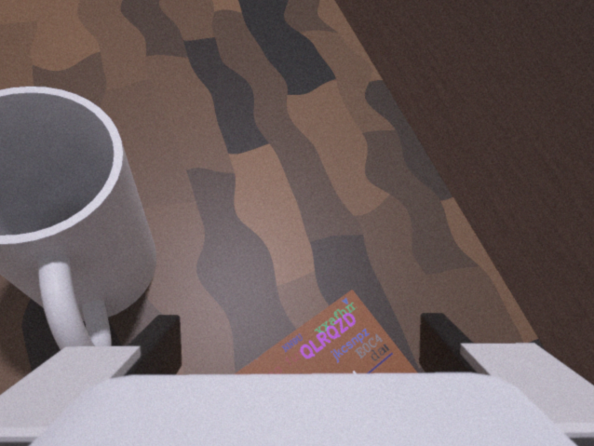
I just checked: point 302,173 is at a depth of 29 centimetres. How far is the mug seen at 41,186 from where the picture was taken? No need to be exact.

Approx. 21 centimetres.

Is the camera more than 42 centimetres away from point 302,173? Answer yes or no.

No.

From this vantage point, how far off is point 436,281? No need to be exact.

Approx. 27 centimetres.

